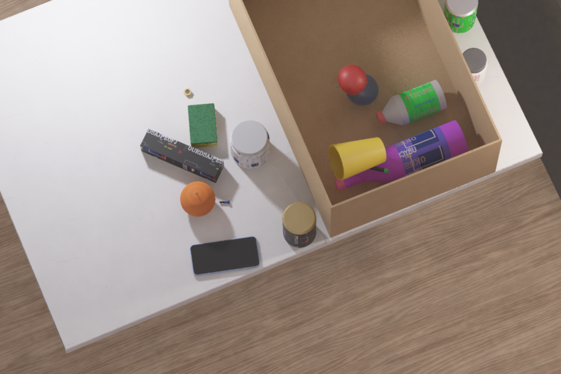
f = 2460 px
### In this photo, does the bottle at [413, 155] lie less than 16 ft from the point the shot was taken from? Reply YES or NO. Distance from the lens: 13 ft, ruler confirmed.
YES

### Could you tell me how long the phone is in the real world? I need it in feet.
0.4 ft end to end.

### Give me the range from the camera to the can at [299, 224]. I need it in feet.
It's 12.8 ft away.

